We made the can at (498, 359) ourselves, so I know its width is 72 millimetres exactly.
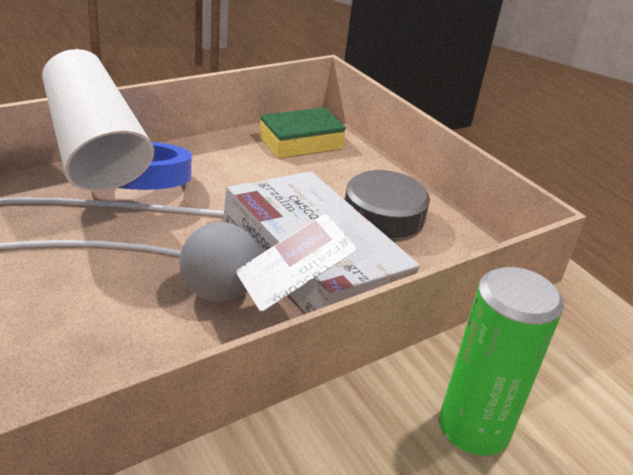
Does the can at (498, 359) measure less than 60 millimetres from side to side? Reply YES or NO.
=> NO
